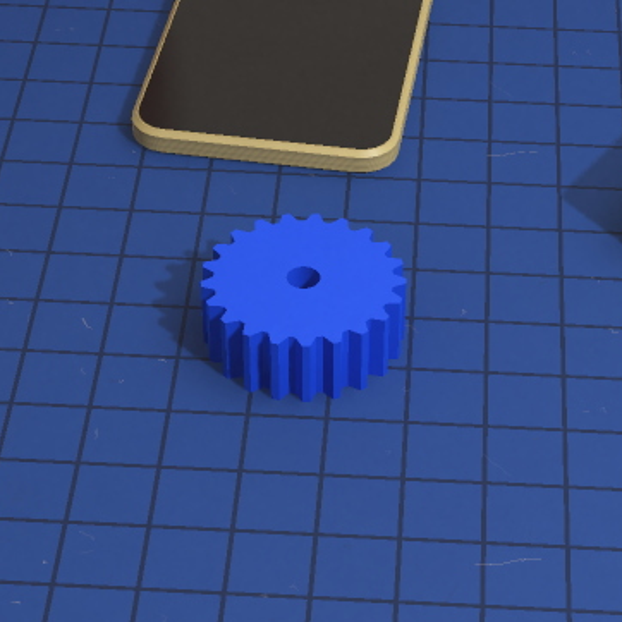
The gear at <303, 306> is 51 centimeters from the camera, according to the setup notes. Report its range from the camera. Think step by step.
Distance: about 51.0 cm (your figure)
There's nothing to calculate: the depth is 51.0 cm.
